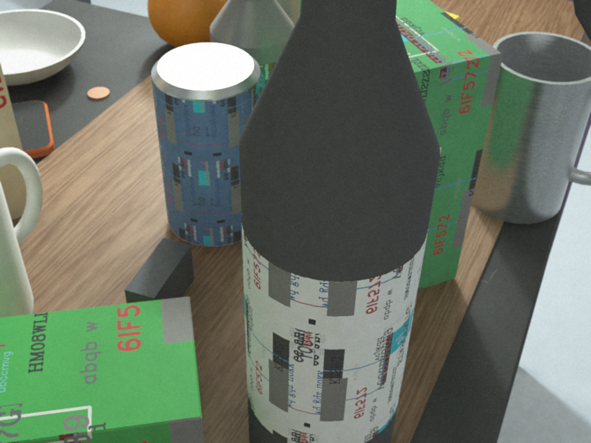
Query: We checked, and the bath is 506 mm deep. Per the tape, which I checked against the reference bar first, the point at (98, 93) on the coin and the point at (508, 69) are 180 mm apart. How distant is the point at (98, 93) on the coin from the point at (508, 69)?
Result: 180 mm
